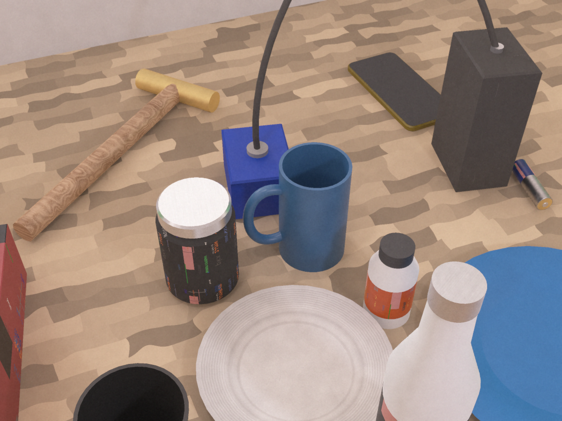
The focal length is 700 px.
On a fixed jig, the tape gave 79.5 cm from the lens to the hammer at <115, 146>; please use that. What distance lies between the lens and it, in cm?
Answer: 79.5 cm
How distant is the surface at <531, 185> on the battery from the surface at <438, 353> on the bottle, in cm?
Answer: 40.9 cm
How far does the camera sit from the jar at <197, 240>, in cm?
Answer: 60.1 cm
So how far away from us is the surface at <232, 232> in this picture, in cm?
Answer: 62.2 cm
